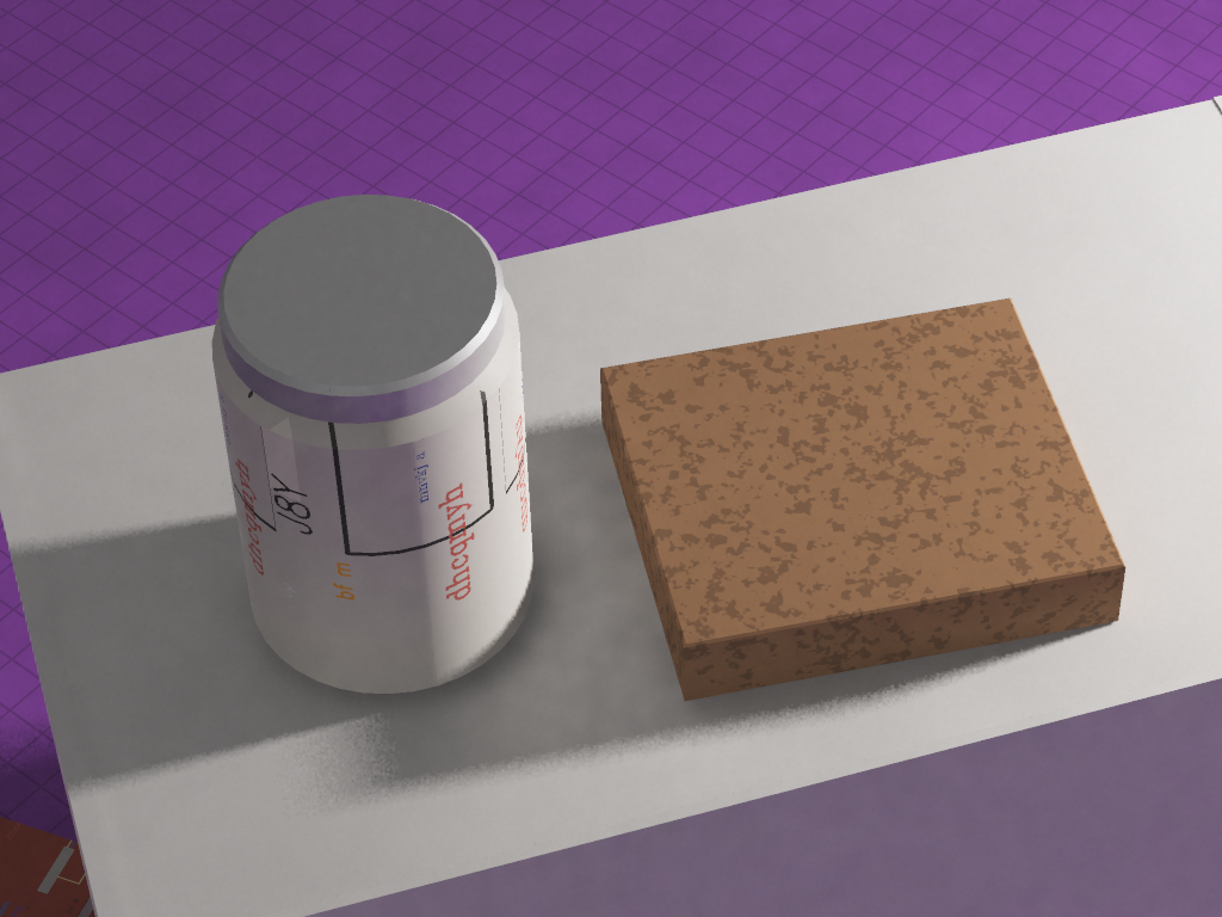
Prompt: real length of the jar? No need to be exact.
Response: I'd put the jar at 15cm.

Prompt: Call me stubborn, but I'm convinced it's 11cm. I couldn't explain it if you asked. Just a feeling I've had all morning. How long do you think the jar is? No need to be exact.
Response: 15cm.

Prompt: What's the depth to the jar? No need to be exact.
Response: Maybe 94cm.

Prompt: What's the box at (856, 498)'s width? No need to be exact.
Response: I'd say 14cm.

